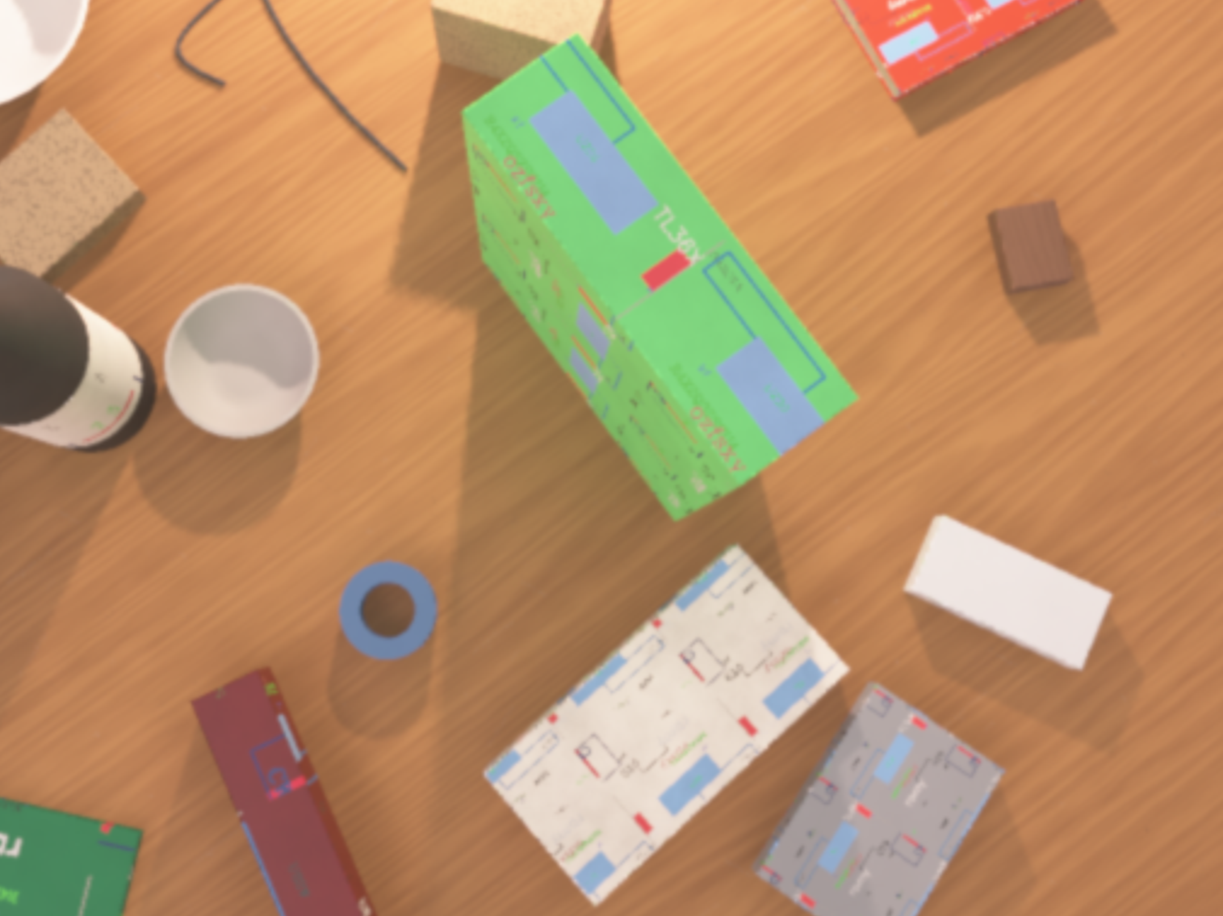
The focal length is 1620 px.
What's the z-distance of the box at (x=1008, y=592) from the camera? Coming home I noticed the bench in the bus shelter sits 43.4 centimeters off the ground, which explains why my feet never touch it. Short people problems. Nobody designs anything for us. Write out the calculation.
Physical size ≈ 4.7 cm
Edges: (990, 630), (1025, 556)
Size in pixels = √((1025 - 990)² + (630 - 556)²) = 82 px
Distance = focal length · physical size / size in pixels = 1620 · 4.7 / 82 = 92.9 cm
